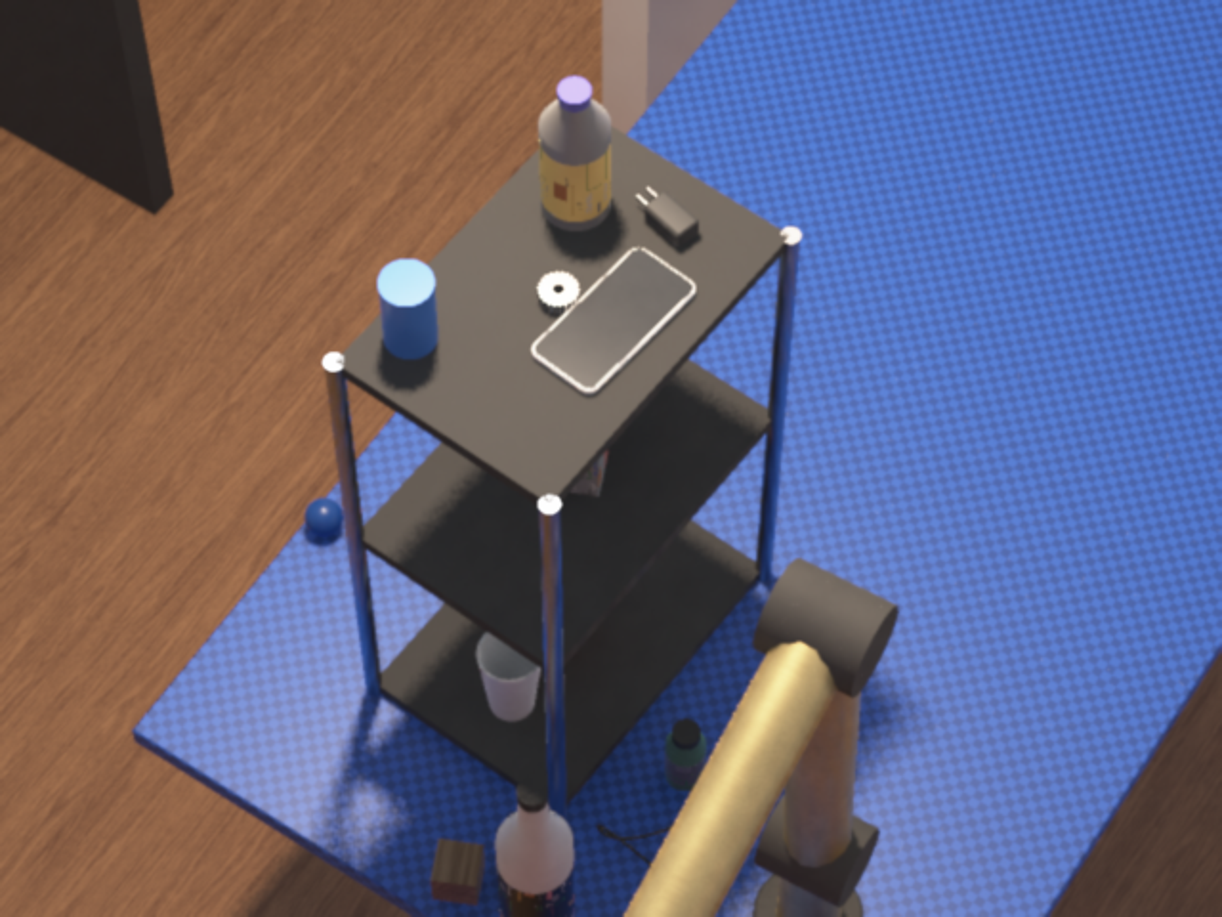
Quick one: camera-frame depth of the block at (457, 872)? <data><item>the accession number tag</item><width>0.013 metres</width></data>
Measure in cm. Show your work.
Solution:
Physical size ≈ 4.9 cm
Opposite edges: (434, 868), (481, 875)
Size in the image = √((481 - 434)² + (875 - 868)²) = 48 px
Focal length ≈ 3370 px
Distance = focal length · physical size / size in the image = 3370 · 4.9 / 48 = 344.0 cm
